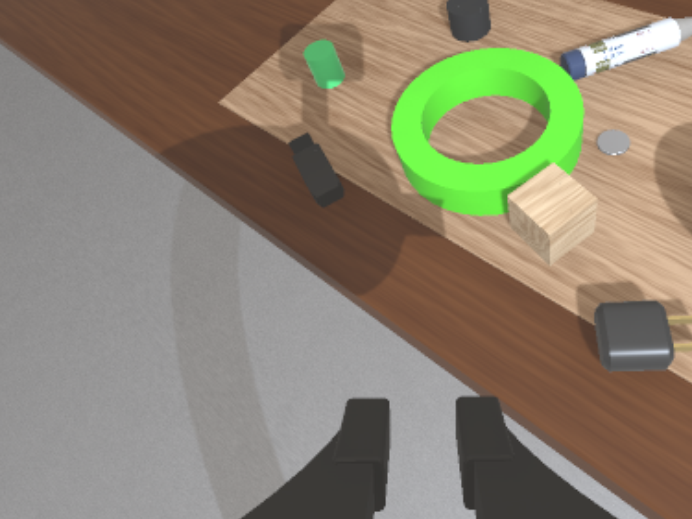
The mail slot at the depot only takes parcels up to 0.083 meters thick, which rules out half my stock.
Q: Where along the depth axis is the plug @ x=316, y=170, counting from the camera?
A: ~0.347 meters
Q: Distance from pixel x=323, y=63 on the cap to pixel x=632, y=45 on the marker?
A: ~0.202 meters
